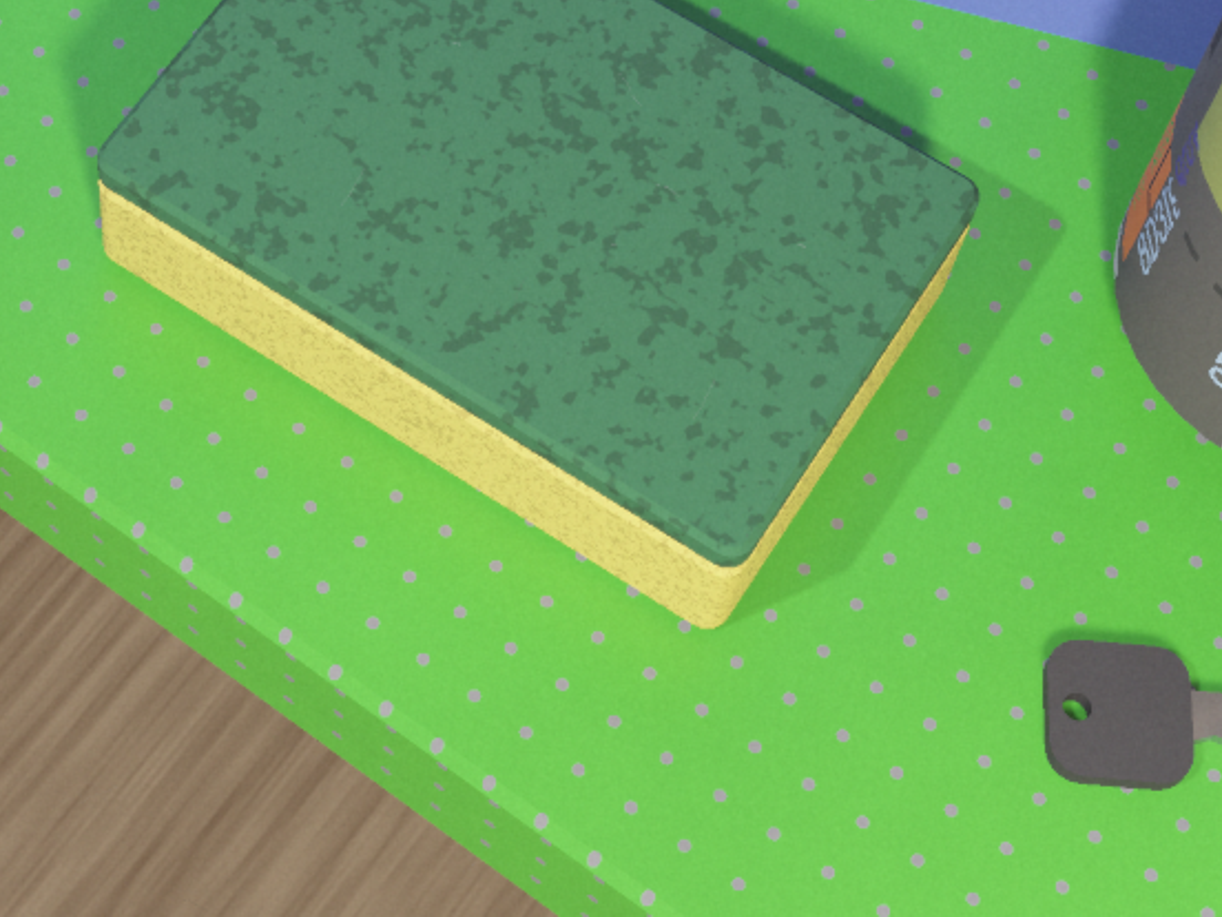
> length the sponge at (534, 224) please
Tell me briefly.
Around 11 cm long.
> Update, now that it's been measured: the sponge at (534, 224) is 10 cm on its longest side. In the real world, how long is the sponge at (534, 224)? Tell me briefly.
10 cm.
